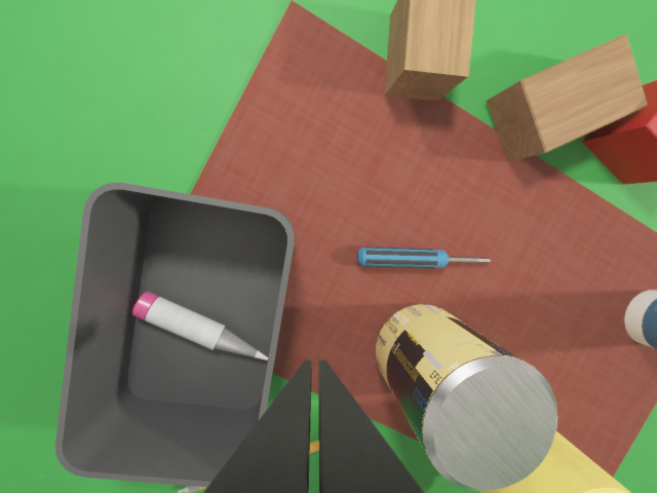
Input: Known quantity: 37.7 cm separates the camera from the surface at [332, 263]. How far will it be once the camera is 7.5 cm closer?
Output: 30.2 cm
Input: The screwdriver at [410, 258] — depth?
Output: About 36.5 cm
